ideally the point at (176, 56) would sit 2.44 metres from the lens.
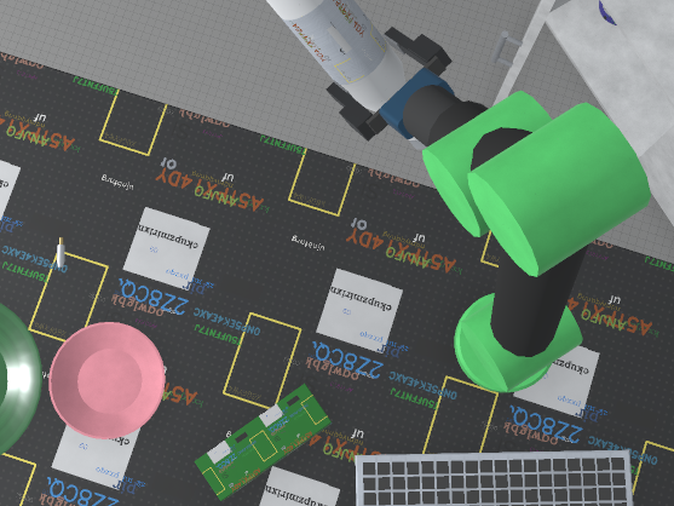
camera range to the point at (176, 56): 2.5 metres
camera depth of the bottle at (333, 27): 1.31 metres
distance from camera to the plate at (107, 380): 1.58 metres
